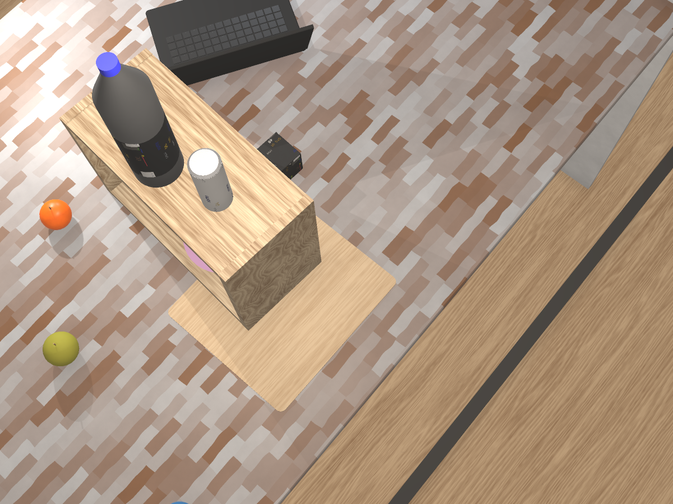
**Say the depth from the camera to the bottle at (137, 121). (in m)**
1.21

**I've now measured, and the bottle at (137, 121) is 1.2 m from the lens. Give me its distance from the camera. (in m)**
1.2

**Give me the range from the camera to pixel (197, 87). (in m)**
1.81

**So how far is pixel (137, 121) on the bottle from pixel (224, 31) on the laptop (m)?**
0.71

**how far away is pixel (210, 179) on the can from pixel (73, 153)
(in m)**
0.63

